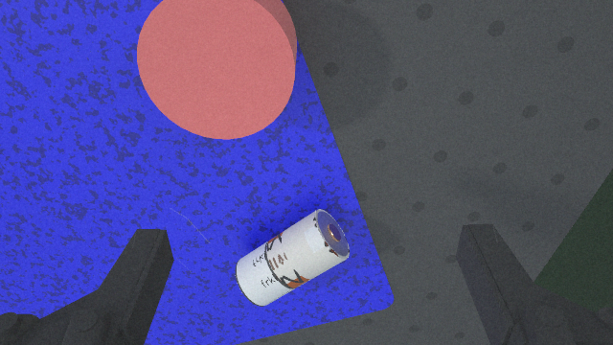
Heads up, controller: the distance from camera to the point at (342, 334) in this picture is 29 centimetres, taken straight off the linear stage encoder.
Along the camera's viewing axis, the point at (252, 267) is 22.7 centimetres out.
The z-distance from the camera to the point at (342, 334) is 29 centimetres.
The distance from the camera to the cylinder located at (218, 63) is 15.8 centimetres.
